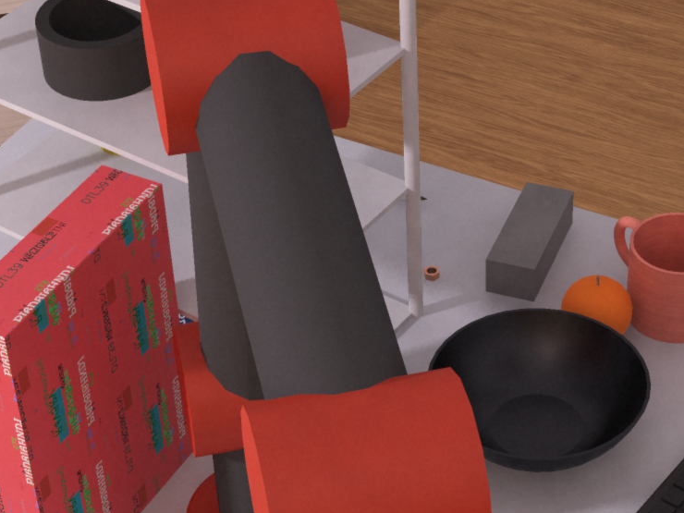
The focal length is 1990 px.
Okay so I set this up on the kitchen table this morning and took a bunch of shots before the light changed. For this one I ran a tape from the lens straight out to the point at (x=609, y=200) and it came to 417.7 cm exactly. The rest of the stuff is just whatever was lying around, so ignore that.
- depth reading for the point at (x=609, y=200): 417.7 cm.
